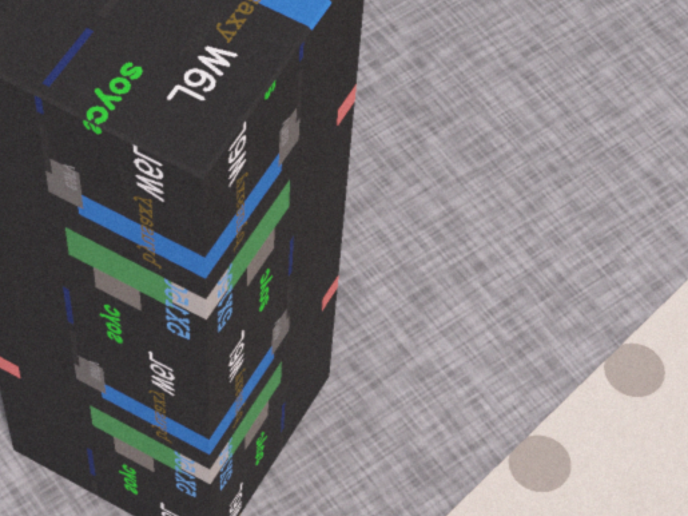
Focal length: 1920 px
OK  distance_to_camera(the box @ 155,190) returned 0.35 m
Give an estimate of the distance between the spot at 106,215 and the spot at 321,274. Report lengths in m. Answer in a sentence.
The 3D distance between the spot at 106,215 and the spot at 321,274 comes to 0.094 m.
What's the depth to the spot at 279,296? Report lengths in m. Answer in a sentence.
The spot at 279,296 has a depth from the camera of 0.425 m.
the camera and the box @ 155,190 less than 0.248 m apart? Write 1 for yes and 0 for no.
0
